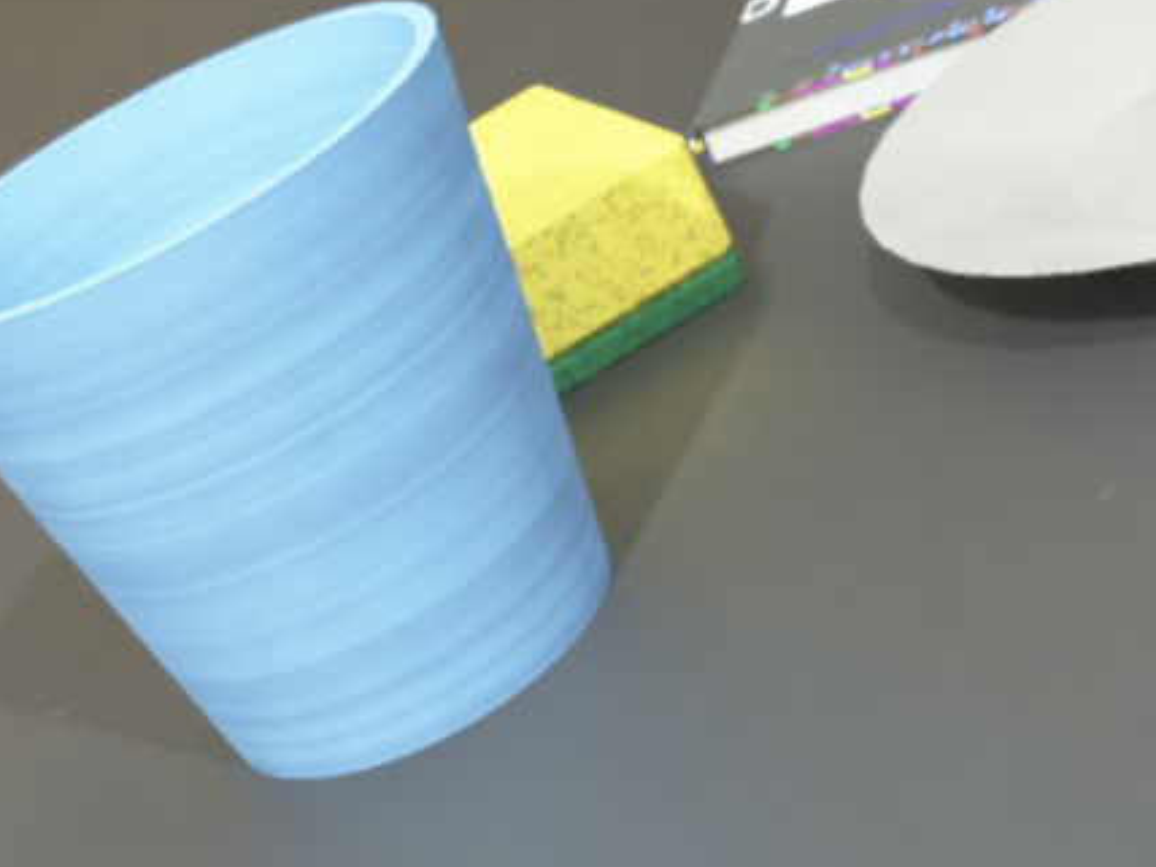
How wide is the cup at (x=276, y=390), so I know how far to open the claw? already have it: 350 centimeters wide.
I think there's been a mix-up: it looks like 7.4 centimeters, not 350 centimeters.
